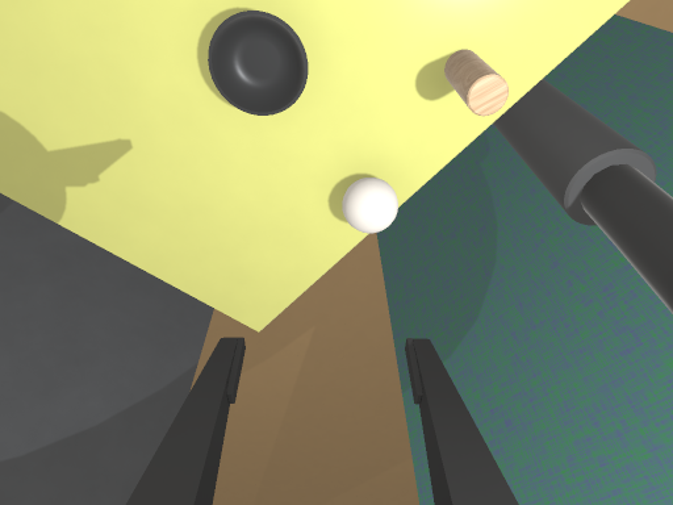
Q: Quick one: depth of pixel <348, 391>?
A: 214 cm.
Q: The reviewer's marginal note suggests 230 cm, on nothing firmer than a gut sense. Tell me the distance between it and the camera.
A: 214 cm.
